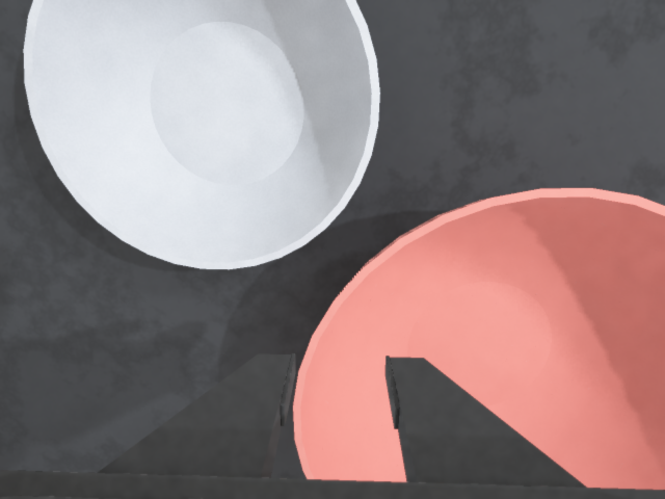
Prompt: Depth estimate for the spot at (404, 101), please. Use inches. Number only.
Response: 7

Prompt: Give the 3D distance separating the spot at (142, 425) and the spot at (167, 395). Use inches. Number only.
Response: 1.1

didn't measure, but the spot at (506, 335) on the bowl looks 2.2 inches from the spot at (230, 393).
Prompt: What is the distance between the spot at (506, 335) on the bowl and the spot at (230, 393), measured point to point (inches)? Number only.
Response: 6.8

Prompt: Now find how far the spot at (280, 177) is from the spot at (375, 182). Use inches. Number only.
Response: 1.8

